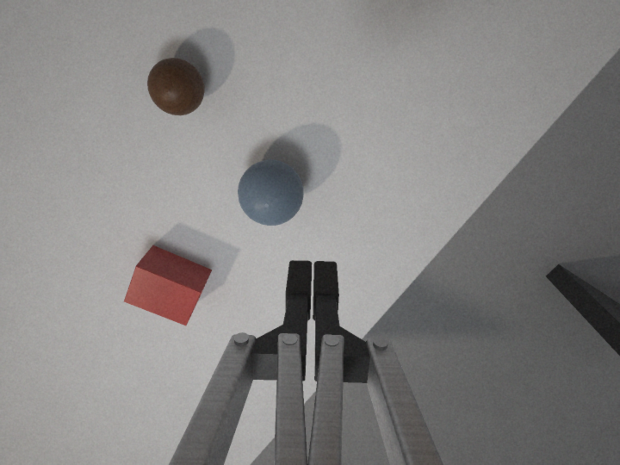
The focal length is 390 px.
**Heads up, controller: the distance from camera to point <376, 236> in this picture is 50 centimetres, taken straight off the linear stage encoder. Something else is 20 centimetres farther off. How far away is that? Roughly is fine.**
70 centimetres

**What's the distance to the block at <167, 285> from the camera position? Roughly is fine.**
48 centimetres

